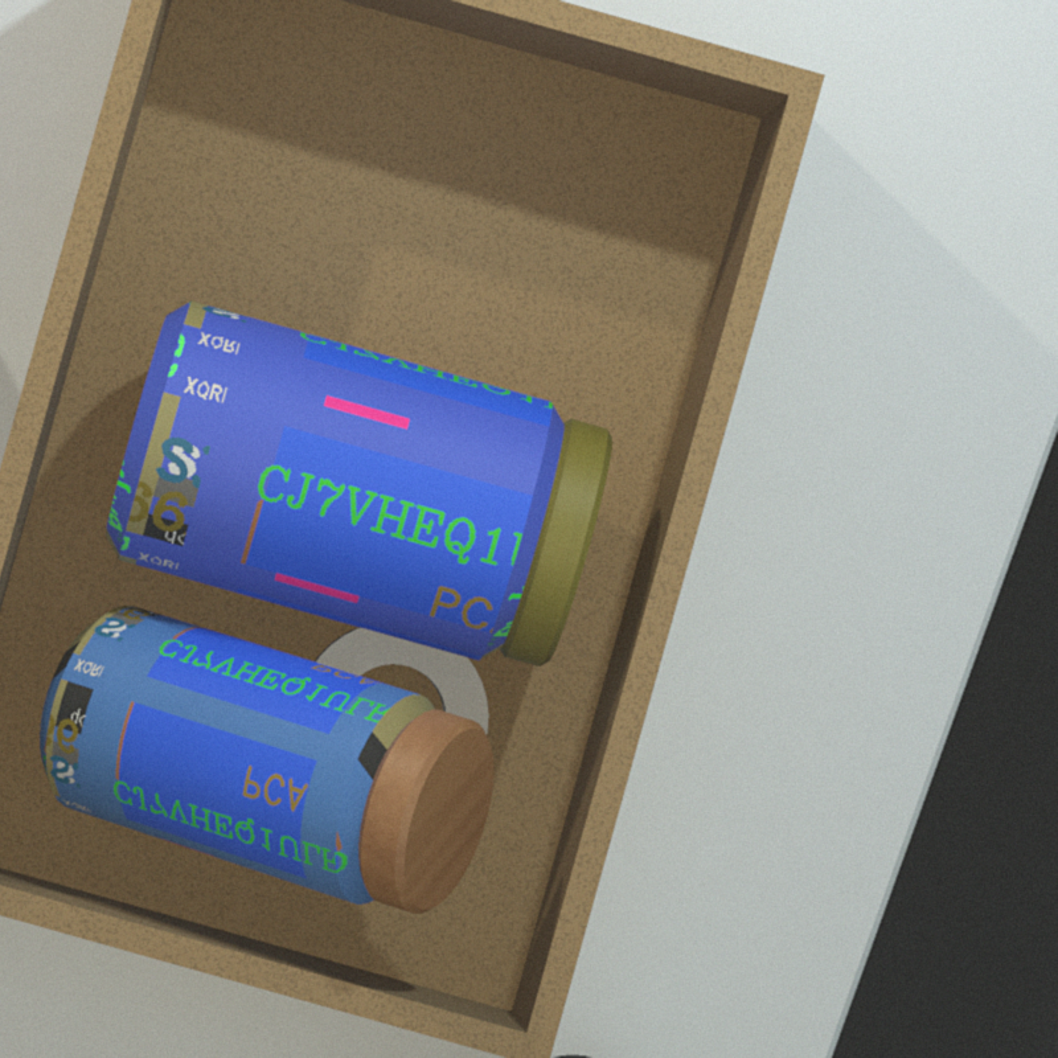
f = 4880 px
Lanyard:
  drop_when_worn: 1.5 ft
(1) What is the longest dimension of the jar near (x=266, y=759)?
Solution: about 0.4 ft
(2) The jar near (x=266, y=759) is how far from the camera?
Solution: about 4.6 ft
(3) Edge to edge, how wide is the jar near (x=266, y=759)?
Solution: about 0.2 ft
